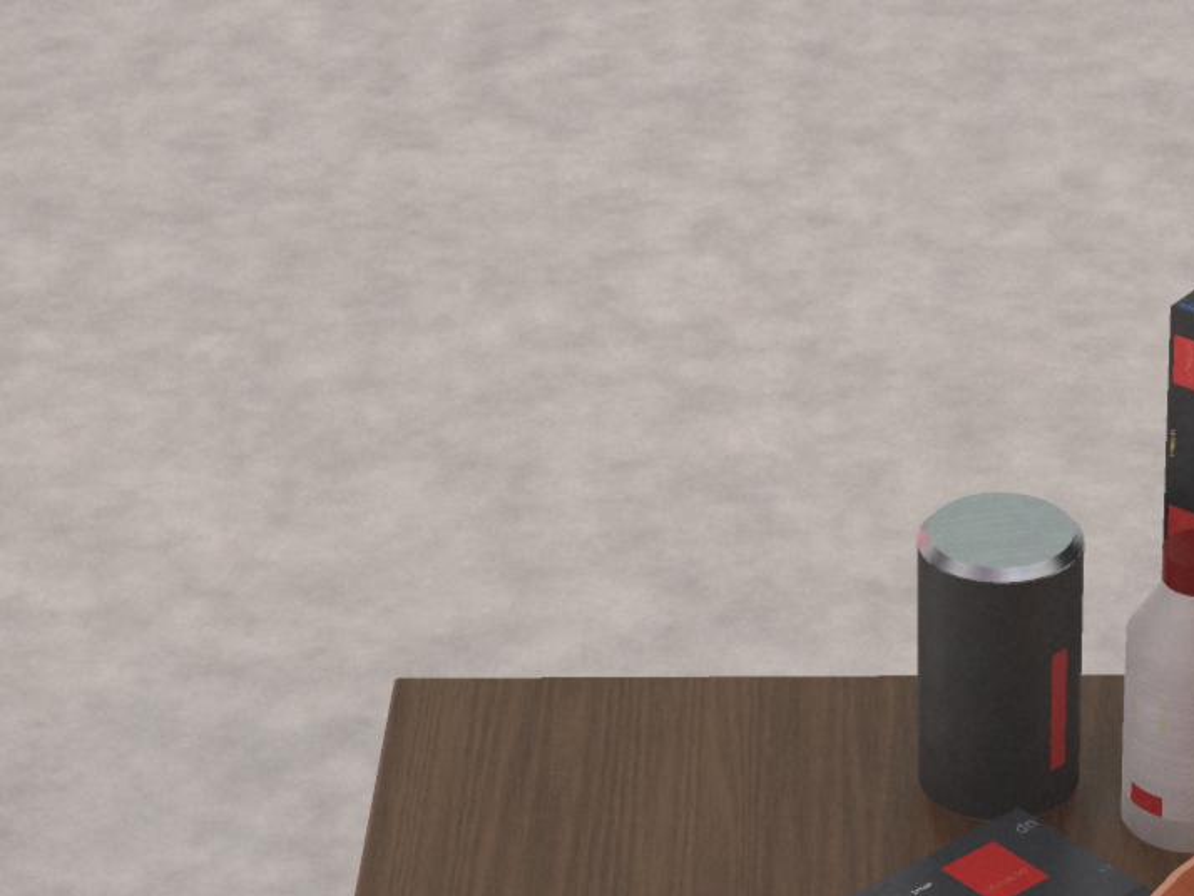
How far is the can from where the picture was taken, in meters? 1.62 m
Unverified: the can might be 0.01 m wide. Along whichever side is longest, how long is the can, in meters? 0.13 m
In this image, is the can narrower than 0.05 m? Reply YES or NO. NO
